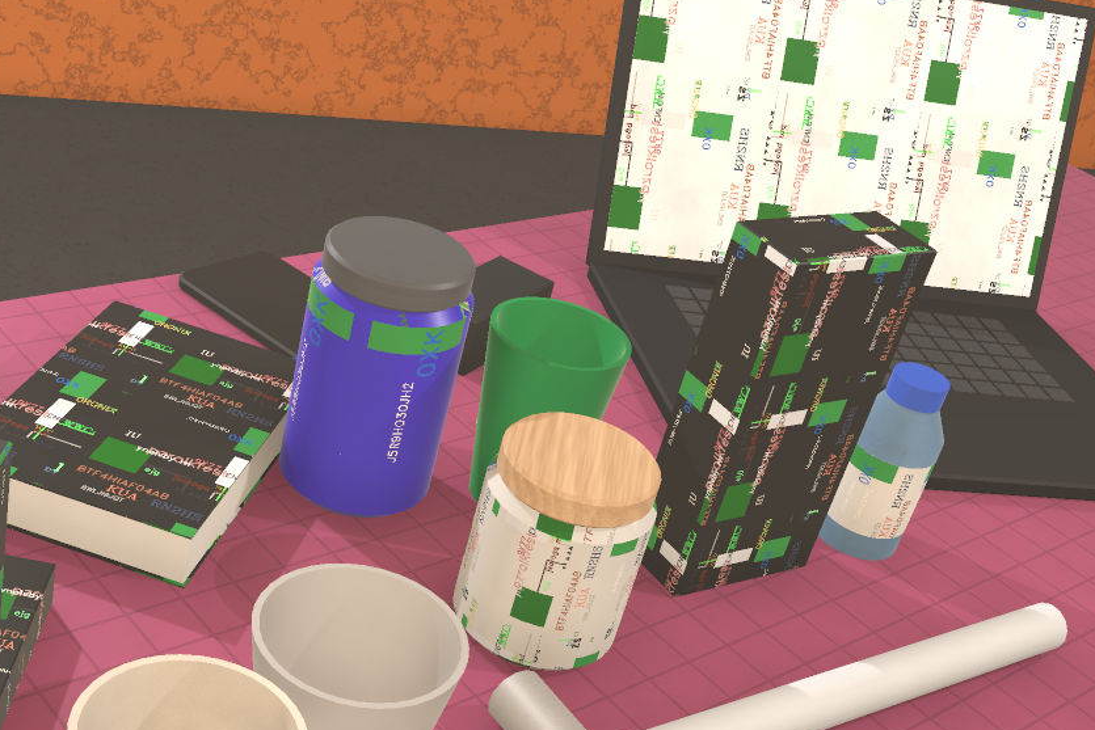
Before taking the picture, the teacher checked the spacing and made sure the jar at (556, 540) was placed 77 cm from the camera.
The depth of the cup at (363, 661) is 73.8 cm.
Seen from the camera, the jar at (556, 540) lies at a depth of 77 cm.
